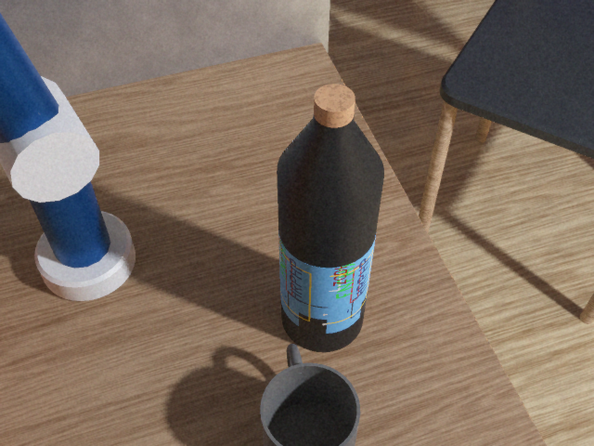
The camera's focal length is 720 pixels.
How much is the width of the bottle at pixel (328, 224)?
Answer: Looks like 8.3 centimeters.
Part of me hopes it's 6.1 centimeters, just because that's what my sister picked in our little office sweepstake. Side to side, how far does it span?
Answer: Close to 8.3 centimeters.
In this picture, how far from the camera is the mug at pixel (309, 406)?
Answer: Depth: 70.2 centimeters.
